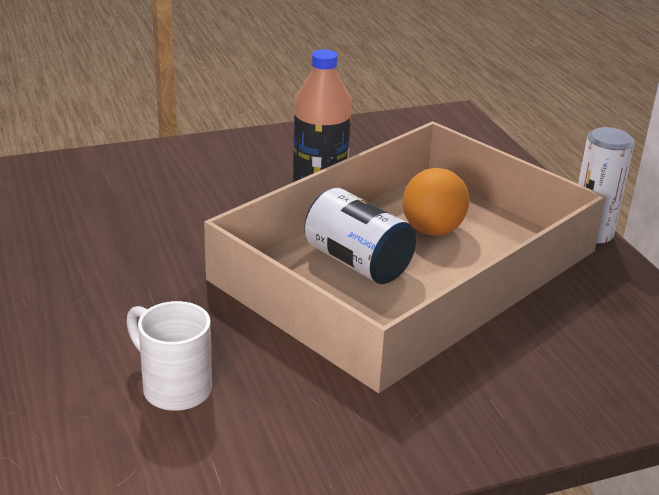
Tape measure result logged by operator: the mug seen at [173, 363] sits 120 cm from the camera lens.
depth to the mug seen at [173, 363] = 120 cm.
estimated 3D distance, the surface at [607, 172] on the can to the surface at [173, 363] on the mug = 72.7 cm.
